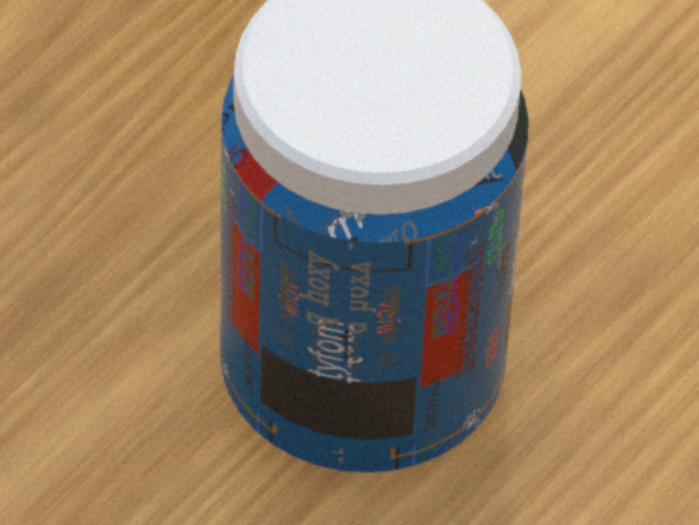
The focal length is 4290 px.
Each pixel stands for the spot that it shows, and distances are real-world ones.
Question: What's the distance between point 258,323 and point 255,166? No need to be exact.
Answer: 2 inches

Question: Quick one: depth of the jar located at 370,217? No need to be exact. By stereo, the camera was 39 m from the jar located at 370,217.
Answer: That 39 m doesn't fit this picture. I'd estimate 39 inches.

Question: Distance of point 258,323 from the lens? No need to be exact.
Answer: 41 inches

